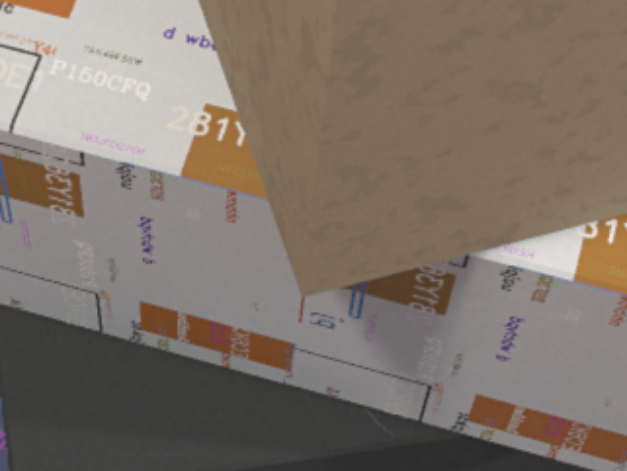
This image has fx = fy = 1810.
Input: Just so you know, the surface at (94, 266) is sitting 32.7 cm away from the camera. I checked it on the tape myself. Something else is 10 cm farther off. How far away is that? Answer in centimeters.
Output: Going by the figure you gave, it's 42.7 cm.
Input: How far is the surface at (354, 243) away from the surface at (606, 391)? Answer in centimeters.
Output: 6.9 cm
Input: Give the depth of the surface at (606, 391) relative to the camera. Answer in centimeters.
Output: The camera is 31.5 cm from the surface at (606, 391).
